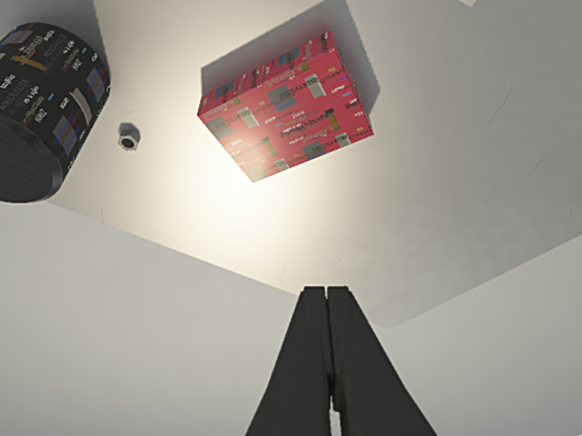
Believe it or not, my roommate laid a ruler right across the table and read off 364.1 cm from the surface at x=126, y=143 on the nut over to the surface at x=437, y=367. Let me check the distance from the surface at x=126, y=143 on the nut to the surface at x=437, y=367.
364.1 cm
